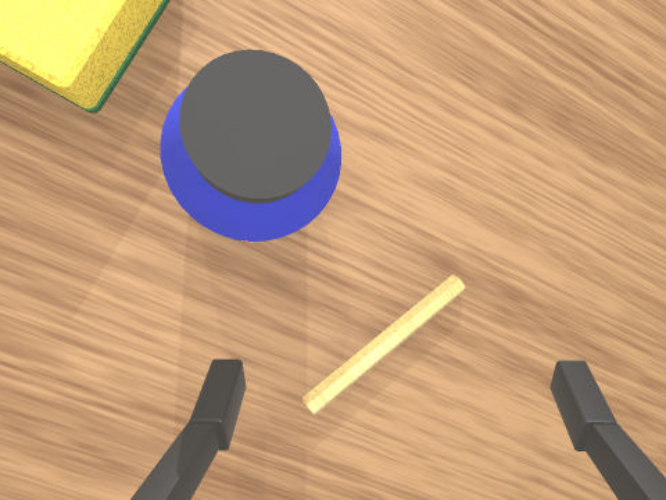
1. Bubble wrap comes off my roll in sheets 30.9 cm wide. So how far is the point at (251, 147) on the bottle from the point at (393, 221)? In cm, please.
12.8 cm
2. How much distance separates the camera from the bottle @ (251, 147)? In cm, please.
10.5 cm
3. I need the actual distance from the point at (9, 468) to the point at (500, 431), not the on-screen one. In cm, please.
20.1 cm
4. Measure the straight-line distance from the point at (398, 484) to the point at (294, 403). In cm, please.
6.1 cm
